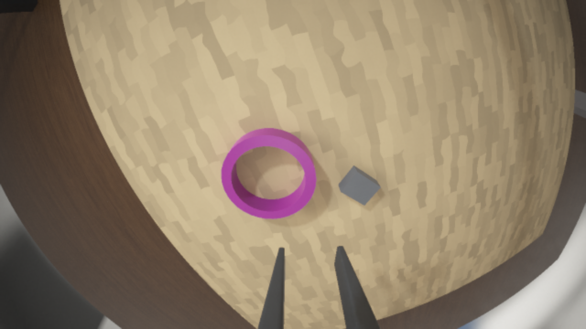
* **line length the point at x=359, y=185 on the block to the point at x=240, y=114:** 14.6 cm.
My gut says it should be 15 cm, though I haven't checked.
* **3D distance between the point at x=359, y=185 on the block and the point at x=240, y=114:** 14.6 cm.
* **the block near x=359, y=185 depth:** 24 cm.
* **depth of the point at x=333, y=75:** 20.6 cm.
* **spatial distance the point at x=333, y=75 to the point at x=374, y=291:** 37.4 cm.
